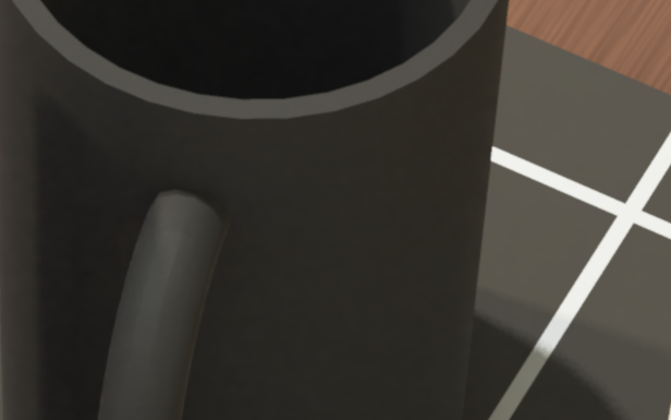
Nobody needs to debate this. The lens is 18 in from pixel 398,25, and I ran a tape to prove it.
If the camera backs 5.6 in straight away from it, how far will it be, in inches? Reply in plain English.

That would be 23.6 in.

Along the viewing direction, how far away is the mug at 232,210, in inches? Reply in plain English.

It's 16.3 in away.

